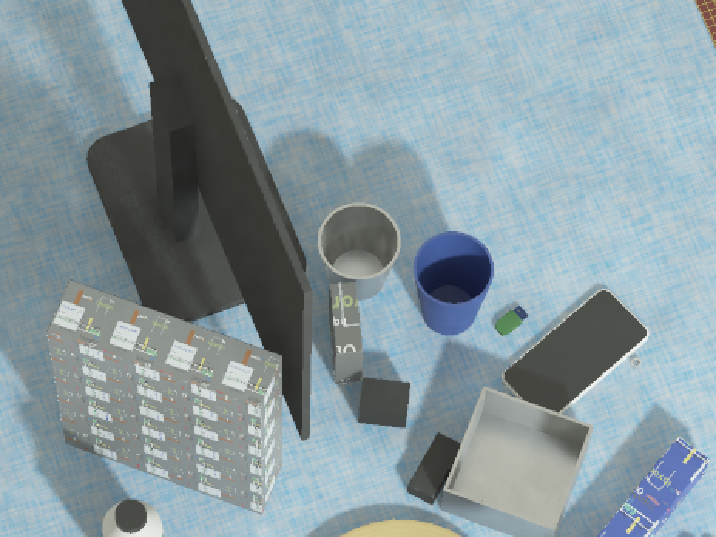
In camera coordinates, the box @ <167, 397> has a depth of 3.37 m.
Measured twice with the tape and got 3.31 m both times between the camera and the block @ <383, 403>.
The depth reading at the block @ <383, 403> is 3.31 m.
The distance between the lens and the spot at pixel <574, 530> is 3.31 m.
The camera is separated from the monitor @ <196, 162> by 3.25 m.
